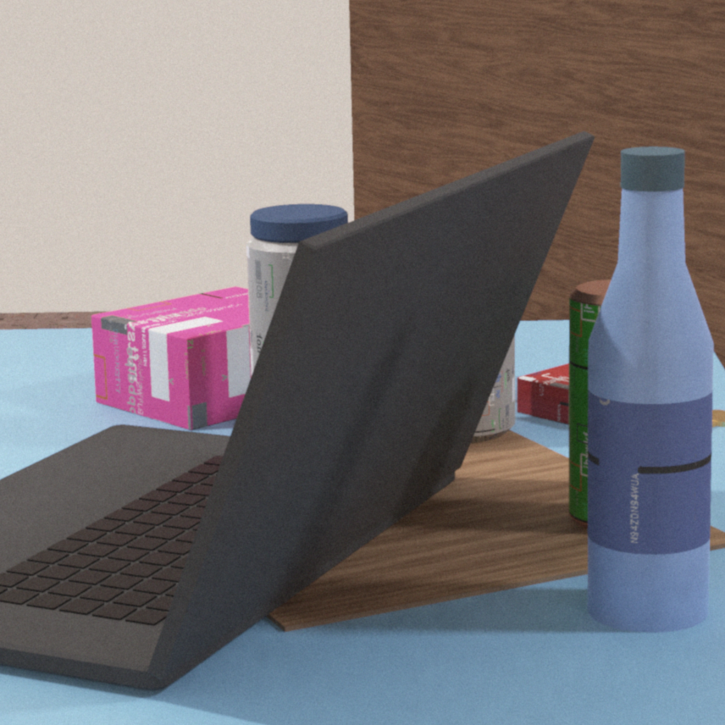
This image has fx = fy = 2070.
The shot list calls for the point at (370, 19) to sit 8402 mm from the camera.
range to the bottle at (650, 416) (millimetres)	981
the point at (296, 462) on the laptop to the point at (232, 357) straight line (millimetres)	439
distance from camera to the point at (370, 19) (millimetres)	6053
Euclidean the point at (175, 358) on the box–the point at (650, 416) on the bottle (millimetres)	476
